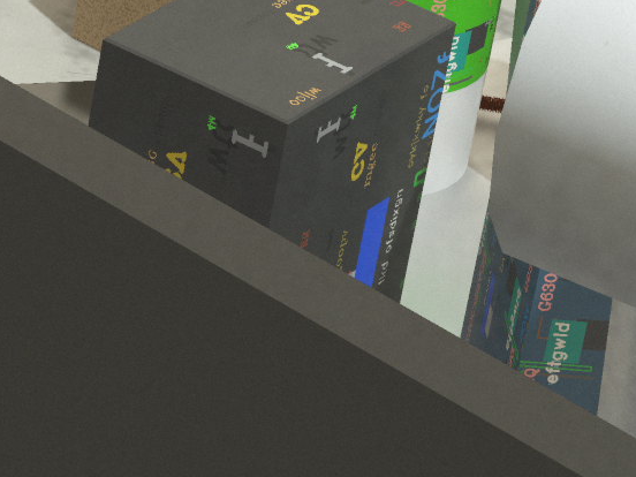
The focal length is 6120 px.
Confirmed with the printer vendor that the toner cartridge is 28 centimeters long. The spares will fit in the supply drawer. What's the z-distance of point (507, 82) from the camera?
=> 217 centimeters.
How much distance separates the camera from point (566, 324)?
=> 180 centimeters.
